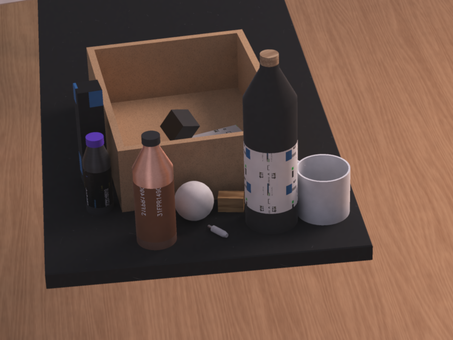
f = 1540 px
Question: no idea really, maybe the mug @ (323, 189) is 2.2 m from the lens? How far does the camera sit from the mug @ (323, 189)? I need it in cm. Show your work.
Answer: Actual size: about 8.6 cm
Endpoints: (298, 189), (349, 189)
Size in pixels = 349 - 298 = 51 px
Depth = focal length * actual size / size in pixels = 1540 * 8.6 / 51 = 259.7 cm
